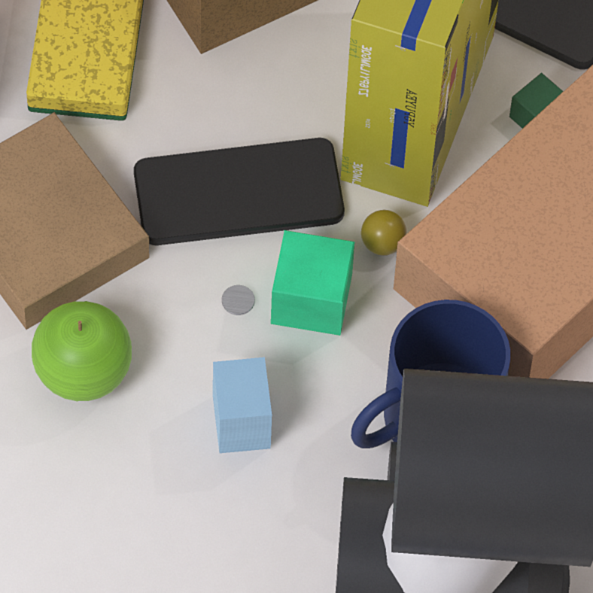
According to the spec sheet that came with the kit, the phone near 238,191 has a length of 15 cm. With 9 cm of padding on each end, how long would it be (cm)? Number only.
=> 33
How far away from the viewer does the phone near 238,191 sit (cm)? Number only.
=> 270
